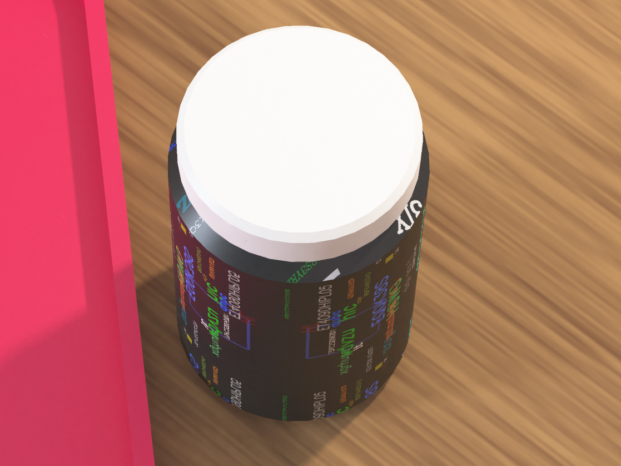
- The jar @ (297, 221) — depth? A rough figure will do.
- 70cm
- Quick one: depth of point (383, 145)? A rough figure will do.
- 71cm
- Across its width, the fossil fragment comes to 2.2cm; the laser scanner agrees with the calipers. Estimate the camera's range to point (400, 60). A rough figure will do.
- 86cm
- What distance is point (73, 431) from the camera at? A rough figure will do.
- 80cm
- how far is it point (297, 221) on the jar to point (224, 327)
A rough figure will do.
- 6cm
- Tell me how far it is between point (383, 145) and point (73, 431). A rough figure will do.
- 15cm
